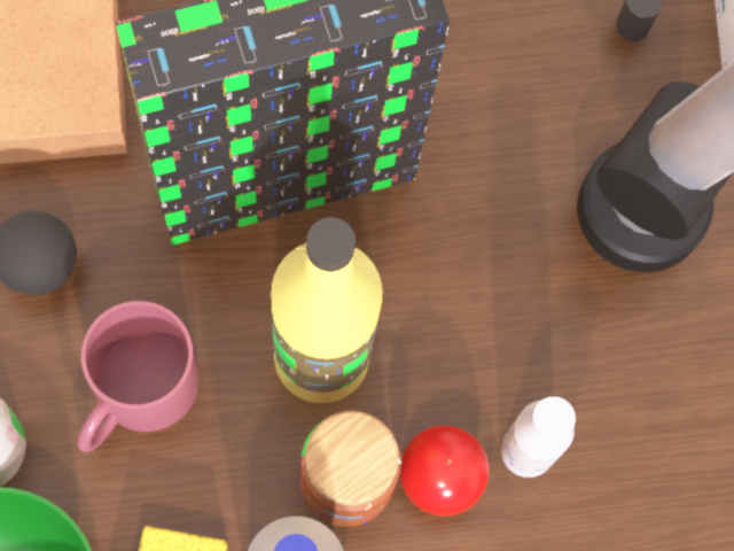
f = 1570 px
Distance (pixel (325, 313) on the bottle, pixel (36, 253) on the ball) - 28.1 cm
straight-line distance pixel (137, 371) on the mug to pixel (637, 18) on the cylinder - 50.3 cm
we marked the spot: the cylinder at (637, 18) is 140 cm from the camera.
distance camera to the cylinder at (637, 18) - 140 cm
